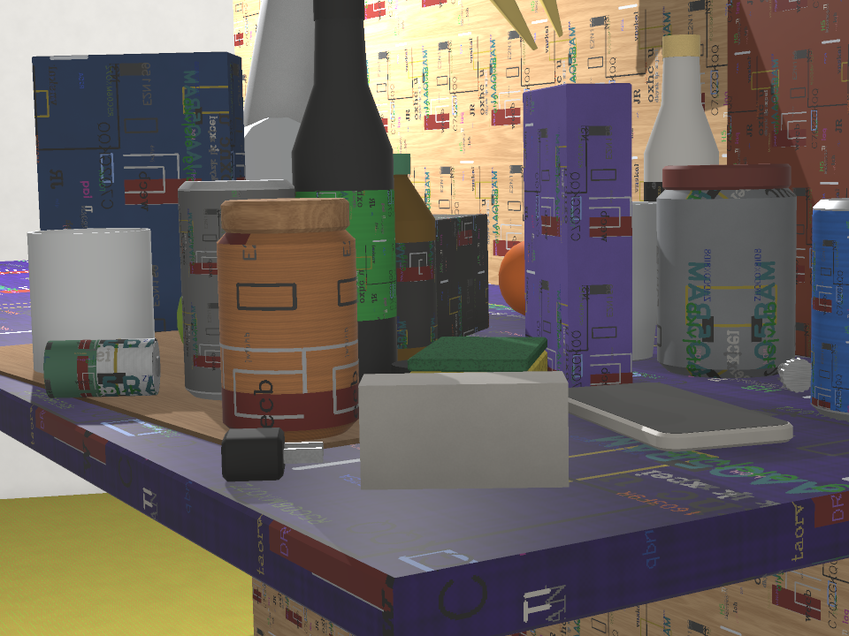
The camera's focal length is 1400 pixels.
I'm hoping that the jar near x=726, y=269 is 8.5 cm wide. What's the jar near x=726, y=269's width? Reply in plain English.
Width-wise, the jar near x=726, y=269 comes in at 8.3 cm.
